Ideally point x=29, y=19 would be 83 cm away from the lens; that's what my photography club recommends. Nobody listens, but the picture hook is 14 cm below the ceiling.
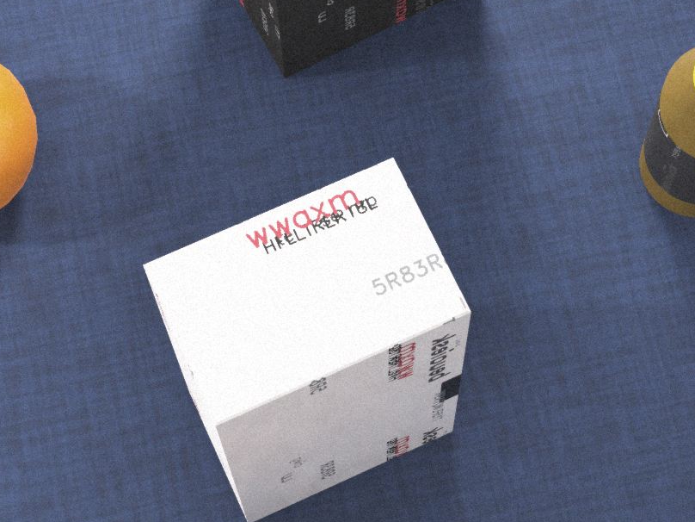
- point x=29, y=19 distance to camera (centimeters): 81
